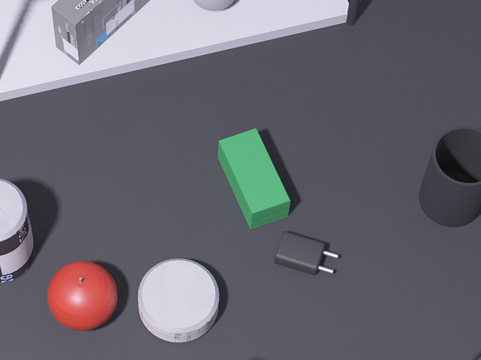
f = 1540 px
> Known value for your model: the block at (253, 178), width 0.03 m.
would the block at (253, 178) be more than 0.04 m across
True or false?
false
